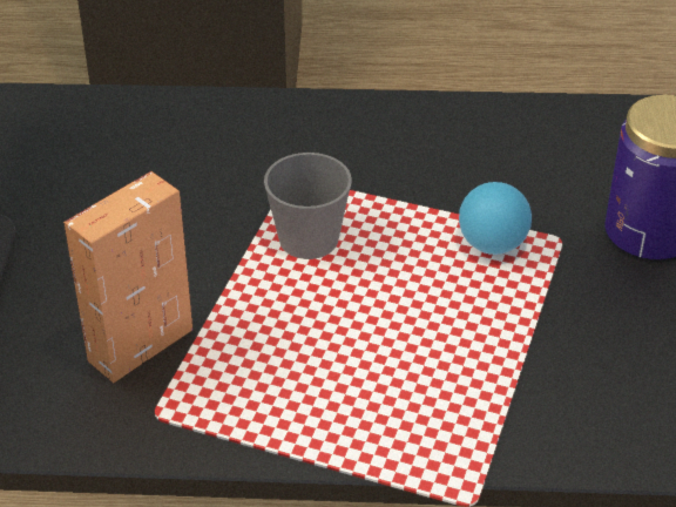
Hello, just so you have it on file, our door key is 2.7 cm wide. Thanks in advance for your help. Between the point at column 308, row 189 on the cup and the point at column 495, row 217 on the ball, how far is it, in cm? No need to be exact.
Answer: Straight line: 19 cm.
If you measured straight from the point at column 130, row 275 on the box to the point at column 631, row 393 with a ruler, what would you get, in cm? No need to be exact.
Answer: Somewhere around 45 cm.
